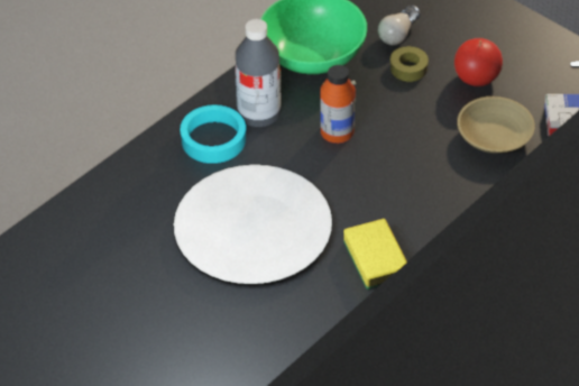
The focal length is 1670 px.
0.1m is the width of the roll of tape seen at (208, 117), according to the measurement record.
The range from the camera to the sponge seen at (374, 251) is 2.4m.
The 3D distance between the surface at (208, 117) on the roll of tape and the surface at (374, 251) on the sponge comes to 0.4m.
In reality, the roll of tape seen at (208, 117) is 0.1m wide.
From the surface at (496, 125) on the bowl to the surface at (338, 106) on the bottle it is 0.3m.
